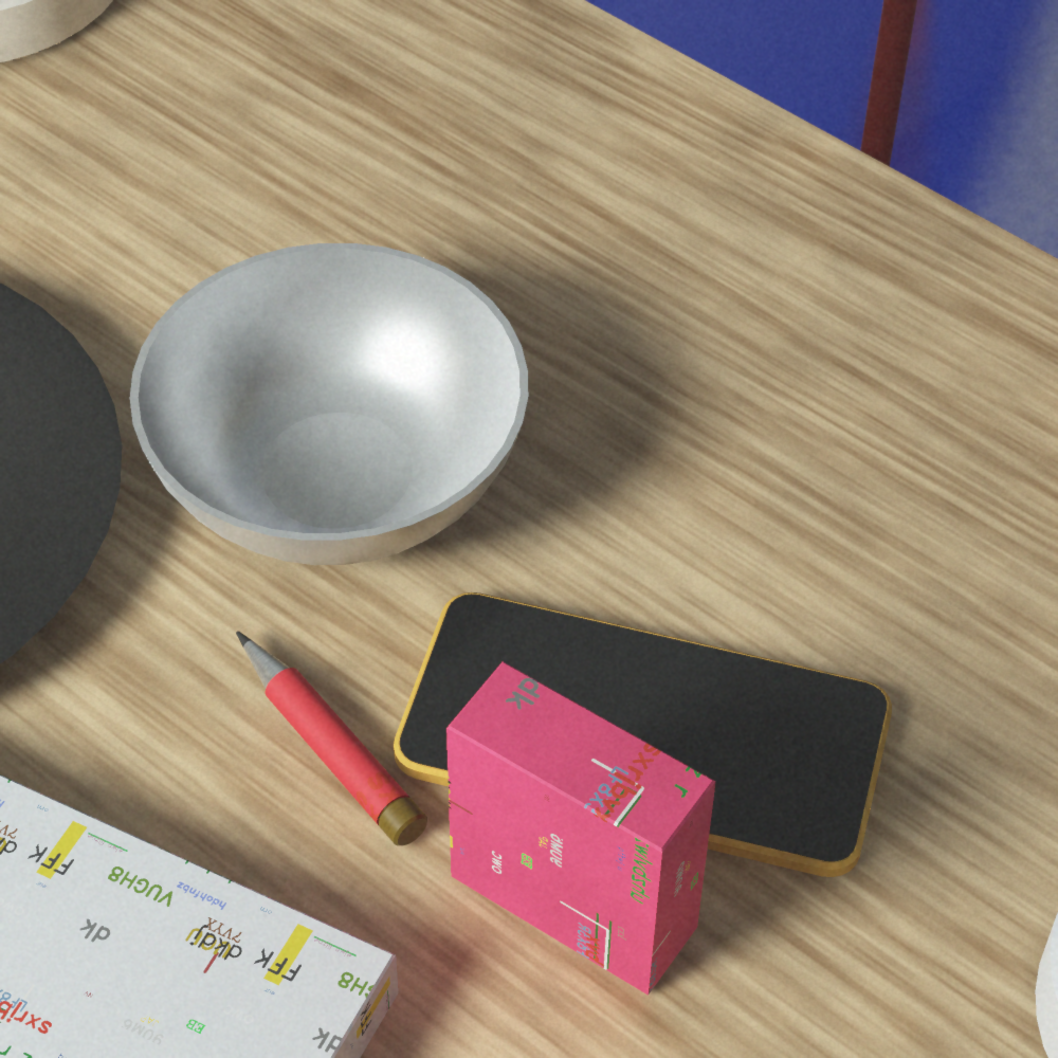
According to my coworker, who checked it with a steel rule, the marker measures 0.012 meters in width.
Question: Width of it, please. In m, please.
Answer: 0.012 meters

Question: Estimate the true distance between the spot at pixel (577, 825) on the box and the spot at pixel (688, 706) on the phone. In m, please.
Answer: About 0.104 meters

